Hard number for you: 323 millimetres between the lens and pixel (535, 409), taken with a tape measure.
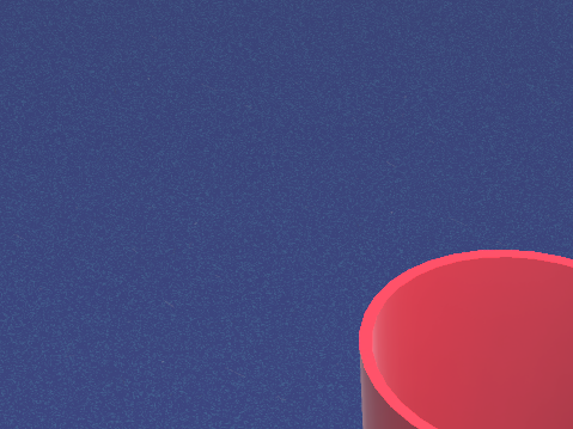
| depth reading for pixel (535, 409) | 323 millimetres |
